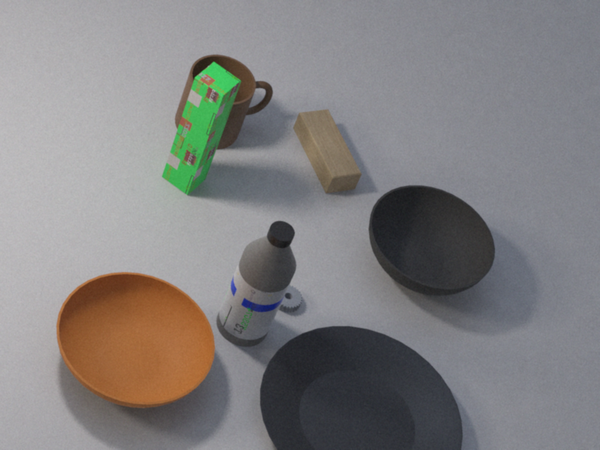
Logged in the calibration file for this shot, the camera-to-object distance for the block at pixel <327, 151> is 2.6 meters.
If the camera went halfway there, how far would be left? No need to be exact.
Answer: 1.3 meters.
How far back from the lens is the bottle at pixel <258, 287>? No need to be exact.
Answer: 2.3 meters.
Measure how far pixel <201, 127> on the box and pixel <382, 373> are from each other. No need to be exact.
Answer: 0.4 meters.
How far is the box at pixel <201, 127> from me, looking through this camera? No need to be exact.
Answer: 2.4 meters.
